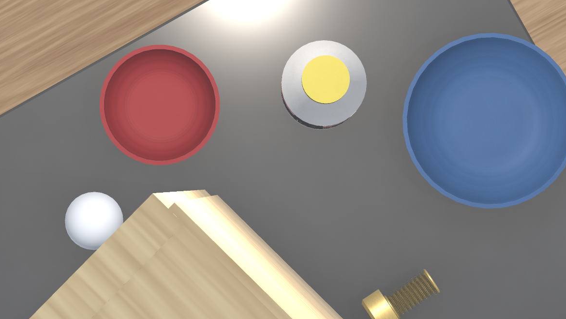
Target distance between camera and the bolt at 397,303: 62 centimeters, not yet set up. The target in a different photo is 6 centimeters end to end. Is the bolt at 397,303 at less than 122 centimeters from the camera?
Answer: nope
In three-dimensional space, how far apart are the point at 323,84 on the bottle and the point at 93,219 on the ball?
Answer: ~21 centimeters
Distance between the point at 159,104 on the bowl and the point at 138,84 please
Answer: ~2 centimeters
